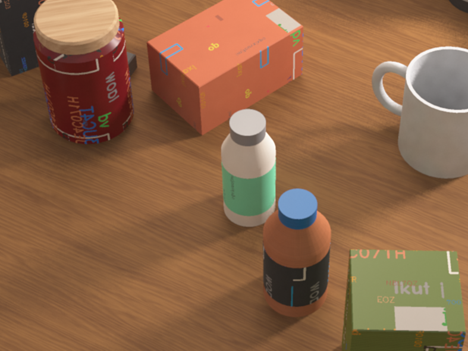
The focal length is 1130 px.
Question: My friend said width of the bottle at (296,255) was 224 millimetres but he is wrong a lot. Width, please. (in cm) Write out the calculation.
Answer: Depth: about 89.1 cm
Opposite edges: (263, 252), (329, 252)
Apparent span = 329 - 263 = 66 px
Real span = depth * apparent span / focal length = 89.1 * 66 / 1130 = 5.2 cm
